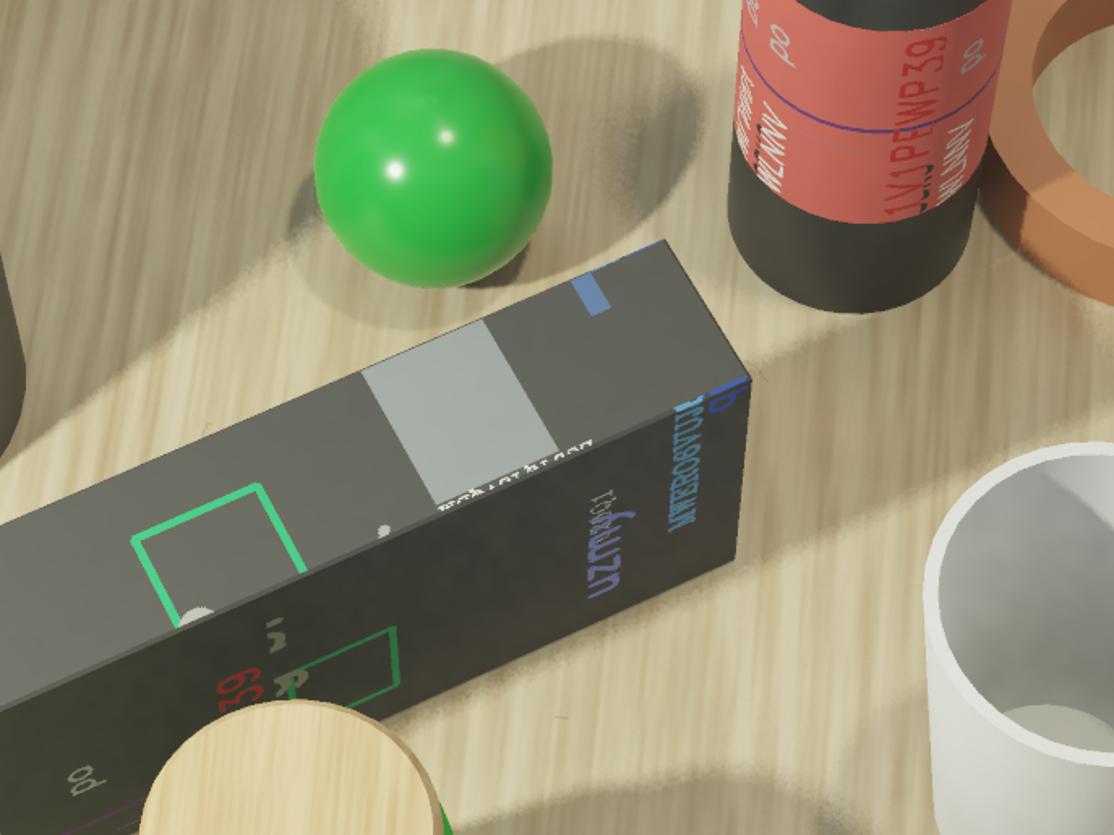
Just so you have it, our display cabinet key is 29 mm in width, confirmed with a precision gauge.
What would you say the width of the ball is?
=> 55 mm
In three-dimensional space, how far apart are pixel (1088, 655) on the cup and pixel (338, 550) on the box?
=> 174 mm
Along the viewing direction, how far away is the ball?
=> 874 mm
